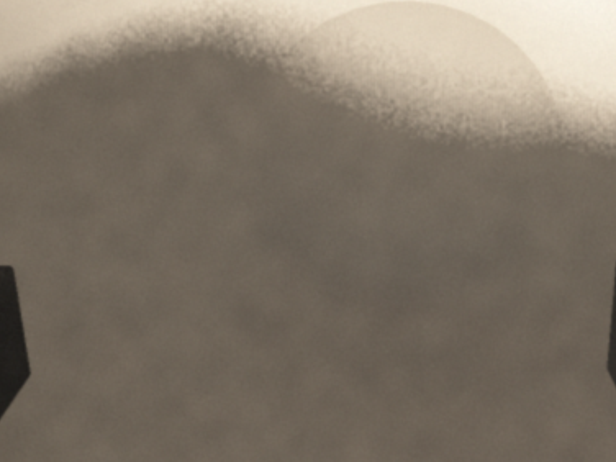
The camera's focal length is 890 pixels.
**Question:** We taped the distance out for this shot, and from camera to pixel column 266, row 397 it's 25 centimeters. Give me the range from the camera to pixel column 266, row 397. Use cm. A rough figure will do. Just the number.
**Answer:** 25

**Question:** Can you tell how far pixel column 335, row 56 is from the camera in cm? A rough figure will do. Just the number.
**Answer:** 23

